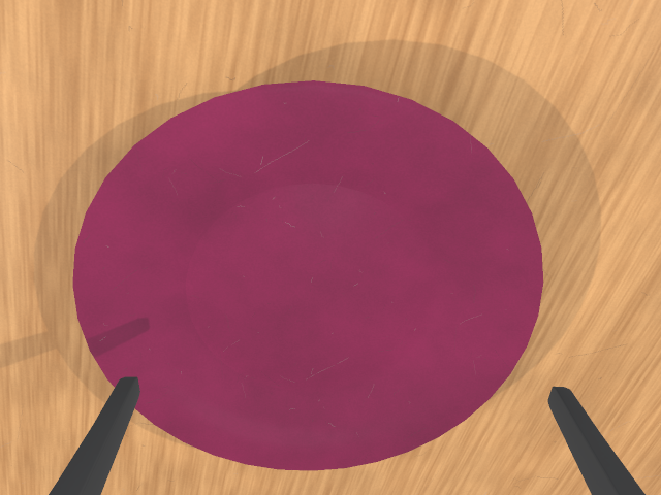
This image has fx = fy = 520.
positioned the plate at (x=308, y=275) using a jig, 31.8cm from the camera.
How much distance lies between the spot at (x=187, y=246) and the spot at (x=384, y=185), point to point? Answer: 11.9cm.
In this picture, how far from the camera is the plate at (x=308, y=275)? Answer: 31.8cm.
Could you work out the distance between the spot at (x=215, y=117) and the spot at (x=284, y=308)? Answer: 13cm.
